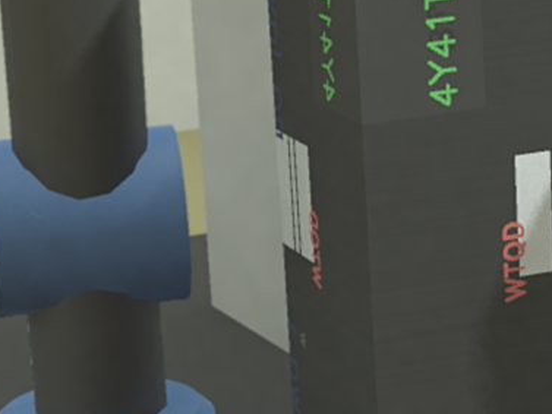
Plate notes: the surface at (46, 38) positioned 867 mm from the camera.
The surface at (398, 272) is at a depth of 798 mm.
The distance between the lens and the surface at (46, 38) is 867 mm.
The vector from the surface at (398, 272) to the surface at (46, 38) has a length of 151 mm.
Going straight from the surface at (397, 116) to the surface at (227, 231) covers 382 mm.
